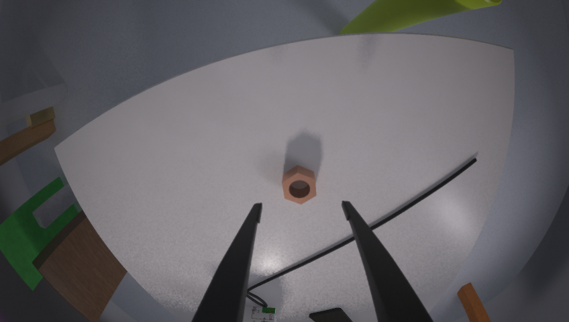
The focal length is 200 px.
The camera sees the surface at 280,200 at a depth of 223 mm.
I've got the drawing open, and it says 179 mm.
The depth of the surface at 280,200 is 179 mm.
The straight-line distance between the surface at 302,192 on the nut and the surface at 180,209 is 131 mm.
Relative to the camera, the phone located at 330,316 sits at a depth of 273 mm.
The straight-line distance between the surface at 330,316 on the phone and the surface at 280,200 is 264 mm.
